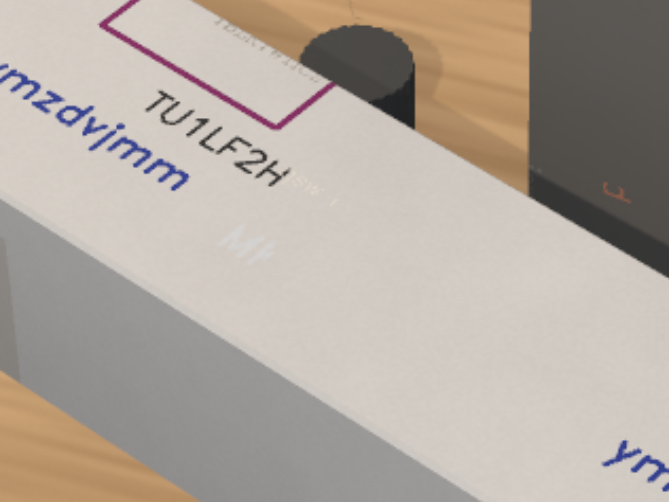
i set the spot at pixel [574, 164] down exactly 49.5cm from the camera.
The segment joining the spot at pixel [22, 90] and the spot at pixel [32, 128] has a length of 0.6cm.
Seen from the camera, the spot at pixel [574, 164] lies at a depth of 49.5cm.
